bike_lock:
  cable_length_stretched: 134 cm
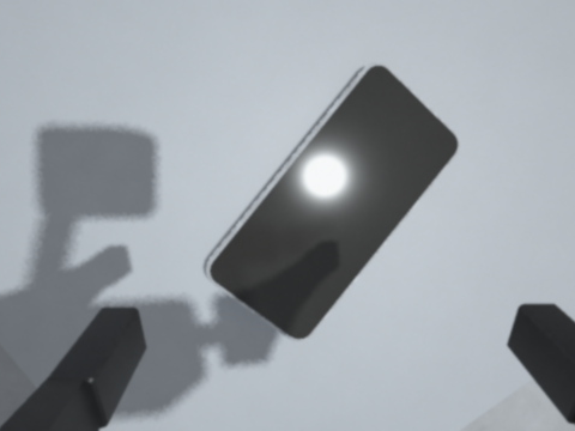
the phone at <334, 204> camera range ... 18 cm
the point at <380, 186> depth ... 19 cm
